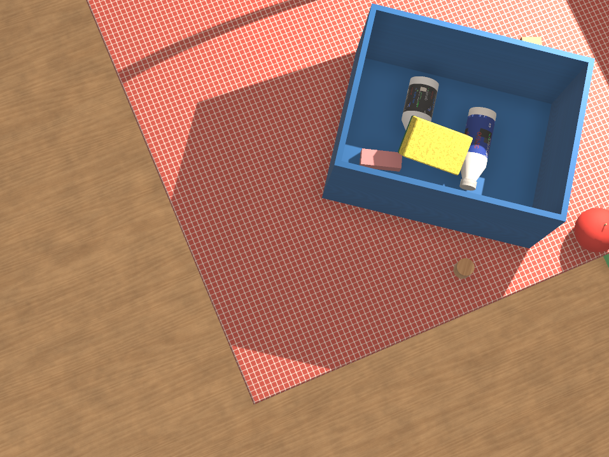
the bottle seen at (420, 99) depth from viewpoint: 2.06m.
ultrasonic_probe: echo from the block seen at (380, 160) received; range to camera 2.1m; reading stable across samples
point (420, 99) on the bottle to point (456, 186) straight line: 0.18m.
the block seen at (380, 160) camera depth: 2.1m.
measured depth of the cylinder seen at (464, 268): 2.06m.
